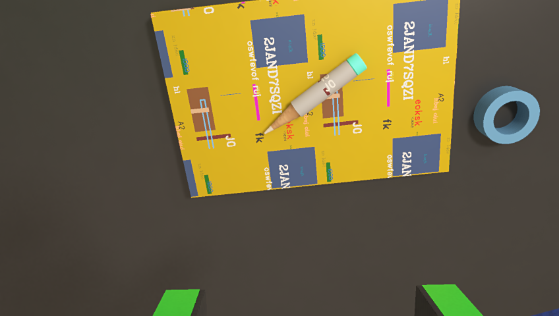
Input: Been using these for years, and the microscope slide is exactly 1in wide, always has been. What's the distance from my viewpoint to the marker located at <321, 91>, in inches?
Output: 12.9in.
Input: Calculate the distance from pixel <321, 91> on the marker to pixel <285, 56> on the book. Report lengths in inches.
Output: 1.6in.
